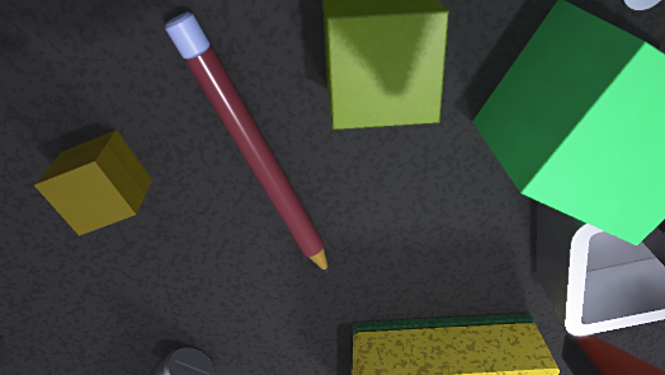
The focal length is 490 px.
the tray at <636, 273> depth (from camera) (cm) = 24.7
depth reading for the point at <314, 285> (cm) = 25.3
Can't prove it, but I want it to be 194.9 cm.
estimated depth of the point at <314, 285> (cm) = 25.3
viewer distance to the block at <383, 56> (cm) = 15.3
